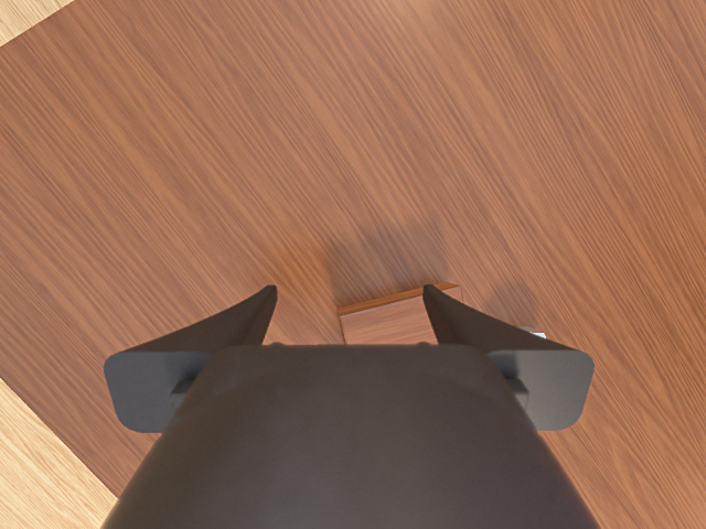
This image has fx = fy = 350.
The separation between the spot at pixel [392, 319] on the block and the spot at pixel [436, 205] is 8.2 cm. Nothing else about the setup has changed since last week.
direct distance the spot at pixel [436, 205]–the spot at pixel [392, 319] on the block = 8.2 cm
